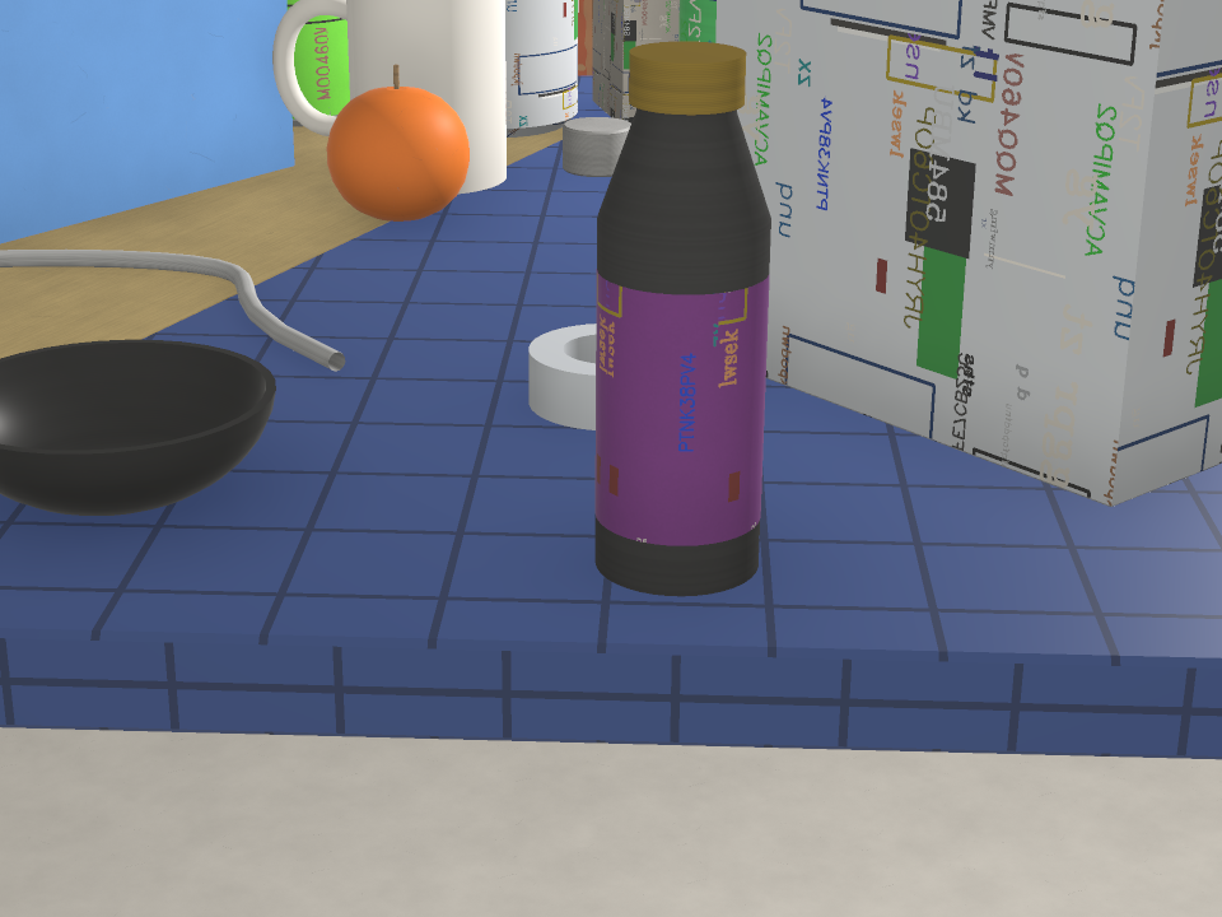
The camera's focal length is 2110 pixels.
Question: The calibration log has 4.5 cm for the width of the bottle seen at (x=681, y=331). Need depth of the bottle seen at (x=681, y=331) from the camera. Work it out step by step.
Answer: Actual size ≈ 4.5 cm (from the question)
Endpoints: (596, 317), (766, 319)
Size in the image = √((766 − 596)² + (319 − 317)²) = 170 px
Distance = focal length × actual size ÷ size in the image = 2110 × 4.5 ÷ 170 = 55.9 cm
